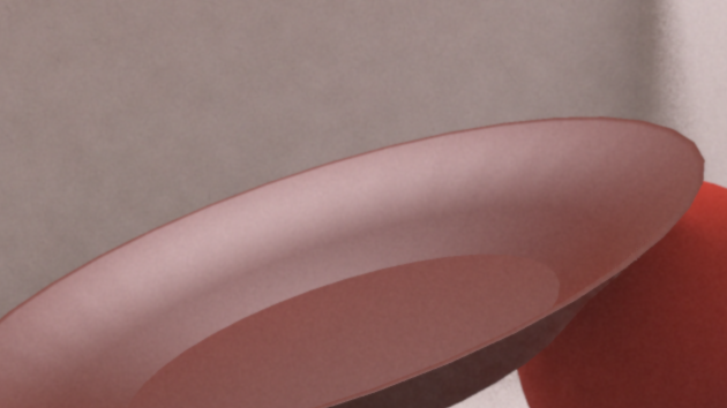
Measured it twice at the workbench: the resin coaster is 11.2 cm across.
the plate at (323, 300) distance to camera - 95.9 cm
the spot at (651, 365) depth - 93.1 cm
